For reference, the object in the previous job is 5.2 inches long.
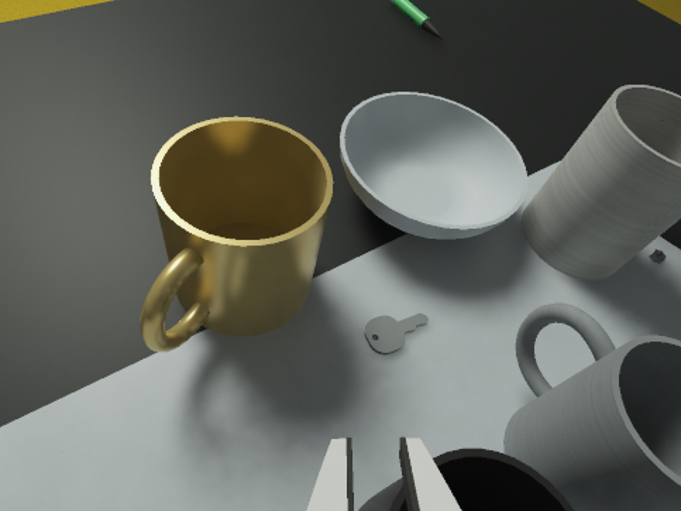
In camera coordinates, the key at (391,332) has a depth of 10.9 inches.
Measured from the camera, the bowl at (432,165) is 14.5 inches away.
